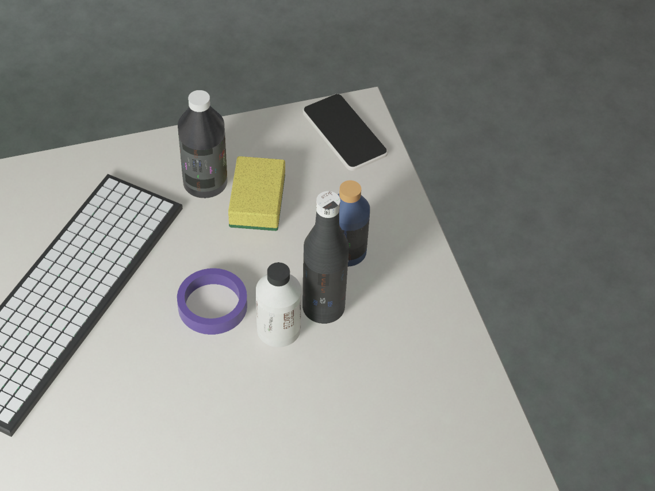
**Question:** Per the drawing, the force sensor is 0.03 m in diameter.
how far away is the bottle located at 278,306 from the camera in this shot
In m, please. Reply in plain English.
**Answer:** Seen from the camera, the bottle located at 278,306 lies at a depth of 1.66 m.

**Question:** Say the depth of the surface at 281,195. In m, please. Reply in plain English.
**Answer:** The surface at 281,195 has a depth from the camera of 1.87 m.

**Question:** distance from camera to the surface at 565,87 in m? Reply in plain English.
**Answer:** The z-distance from the camera to the surface at 565,87 is 3.06 m.

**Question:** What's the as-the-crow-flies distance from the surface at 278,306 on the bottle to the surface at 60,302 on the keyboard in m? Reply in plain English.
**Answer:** Straight-line distance, the surface at 278,306 on the bottle to the surface at 60,302 on the keyboard: 0.32 m.

